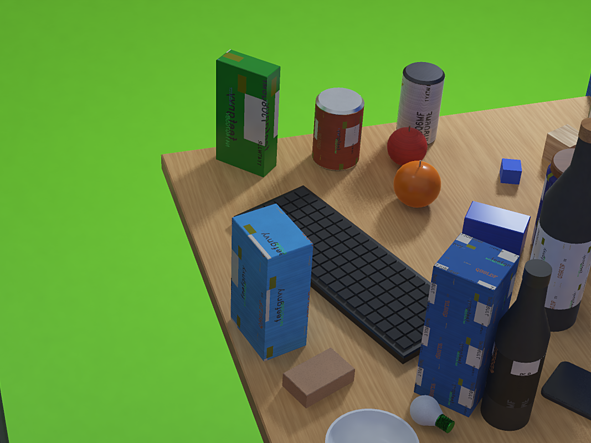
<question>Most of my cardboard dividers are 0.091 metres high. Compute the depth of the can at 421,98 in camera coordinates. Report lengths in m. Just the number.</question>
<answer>1.77</answer>
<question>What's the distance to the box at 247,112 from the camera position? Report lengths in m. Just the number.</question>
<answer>1.69</answer>
